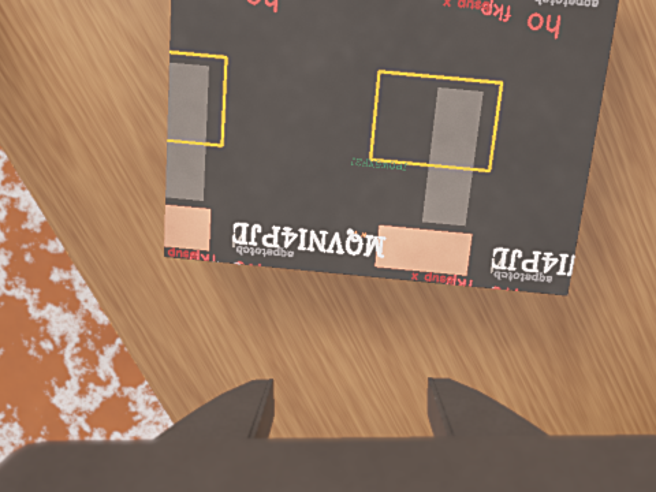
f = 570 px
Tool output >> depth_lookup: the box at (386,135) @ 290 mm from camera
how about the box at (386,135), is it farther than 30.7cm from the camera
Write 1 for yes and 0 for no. 0
